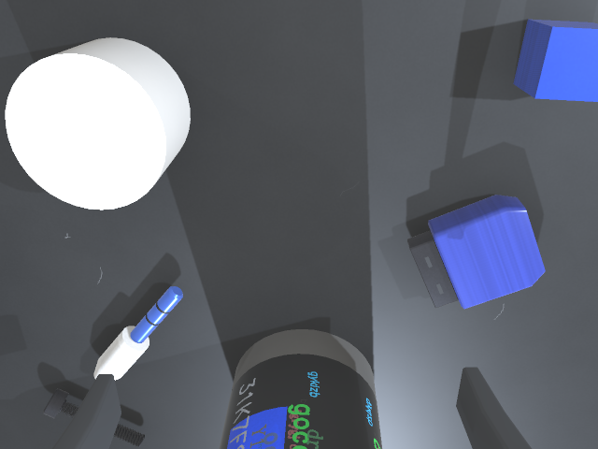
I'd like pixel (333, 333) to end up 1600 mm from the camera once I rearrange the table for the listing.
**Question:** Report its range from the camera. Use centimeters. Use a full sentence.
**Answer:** The distance between the lens and pixel (333, 333) is 21.4 centimeters.

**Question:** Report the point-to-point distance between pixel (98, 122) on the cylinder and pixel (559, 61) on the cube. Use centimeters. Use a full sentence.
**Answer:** Measured point to point, pixel (98, 122) on the cylinder and pixel (559, 61) on the cube are 12.8 centimeters apart.

